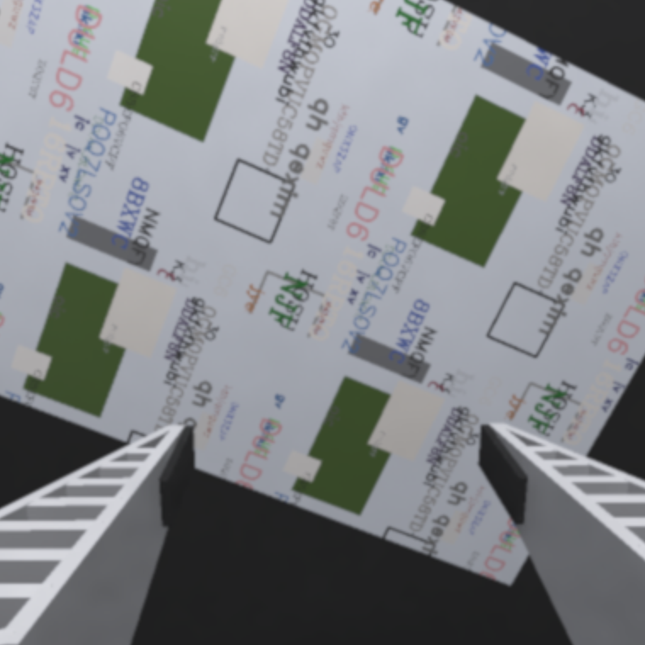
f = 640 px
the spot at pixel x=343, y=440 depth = 0.276 m.
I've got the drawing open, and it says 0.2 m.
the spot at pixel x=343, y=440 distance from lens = 0.2 m.
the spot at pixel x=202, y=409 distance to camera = 0.195 m.
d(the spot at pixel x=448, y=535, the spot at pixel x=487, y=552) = 0.015 m.
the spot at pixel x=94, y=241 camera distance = 0.182 m.
